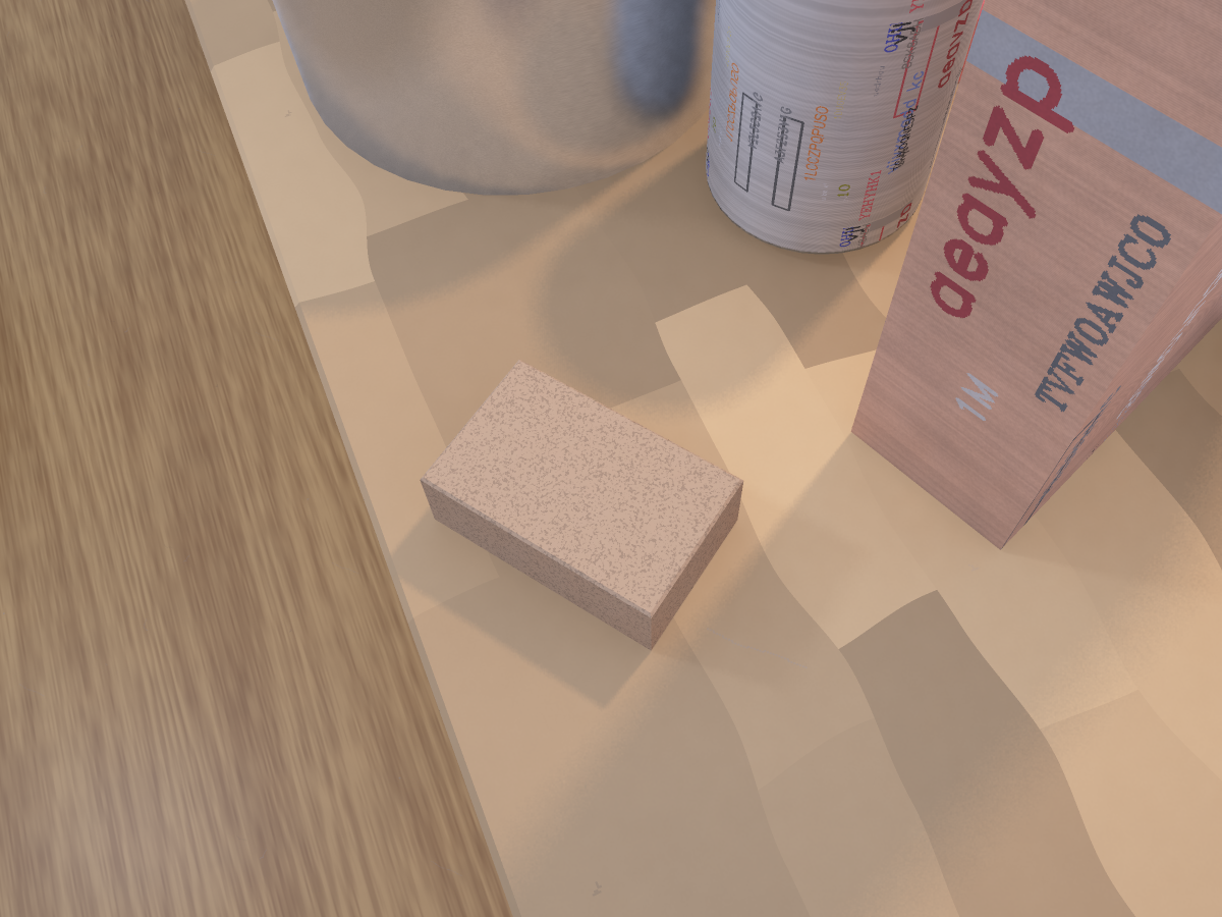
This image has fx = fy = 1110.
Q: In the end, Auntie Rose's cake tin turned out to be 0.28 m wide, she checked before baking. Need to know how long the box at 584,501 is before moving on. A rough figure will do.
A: Roughly 0.08 m
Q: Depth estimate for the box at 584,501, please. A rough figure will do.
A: Roughly 0.29 m
